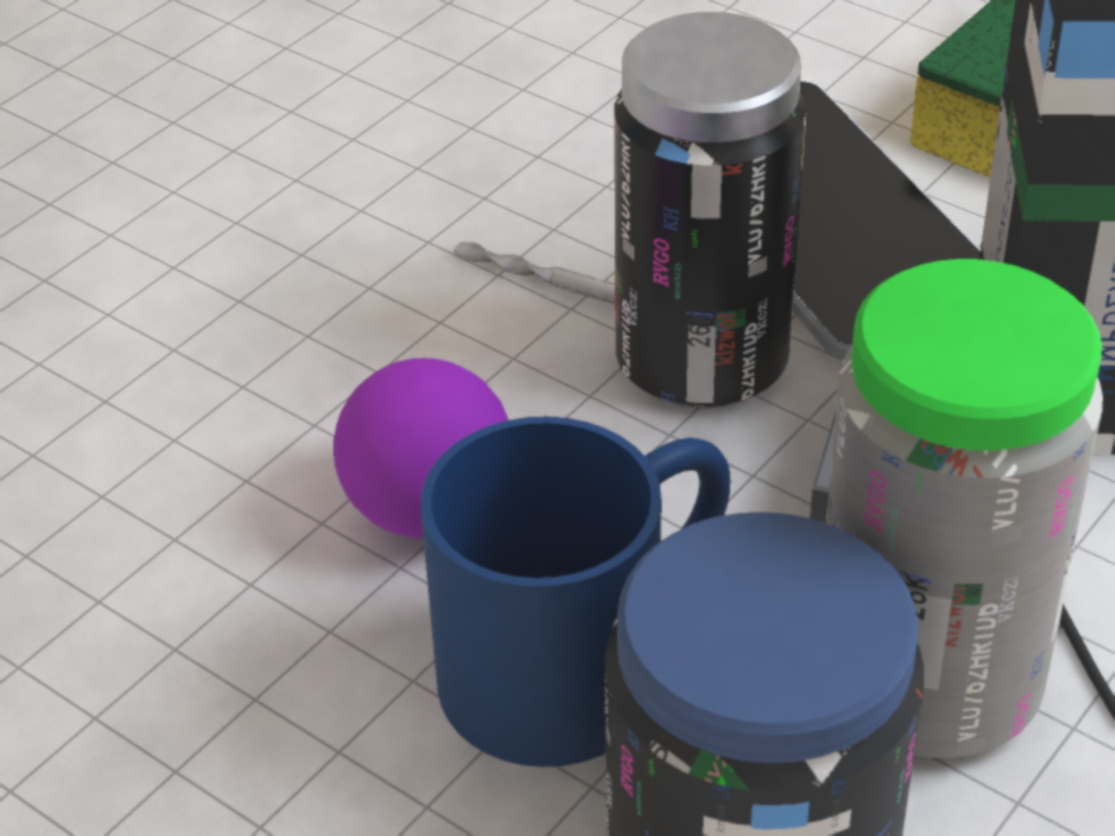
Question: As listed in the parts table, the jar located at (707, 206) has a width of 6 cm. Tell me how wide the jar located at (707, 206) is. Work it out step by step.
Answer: True span = 6.0 cm (given)
So the width is 6.0 cm.
